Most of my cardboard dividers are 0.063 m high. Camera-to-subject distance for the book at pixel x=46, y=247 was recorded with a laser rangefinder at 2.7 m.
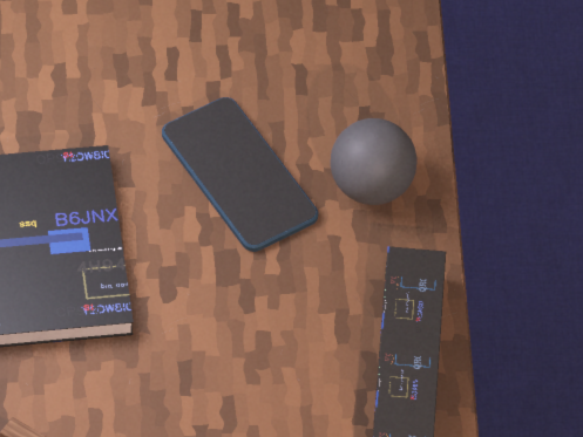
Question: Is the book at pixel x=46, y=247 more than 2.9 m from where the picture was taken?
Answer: no

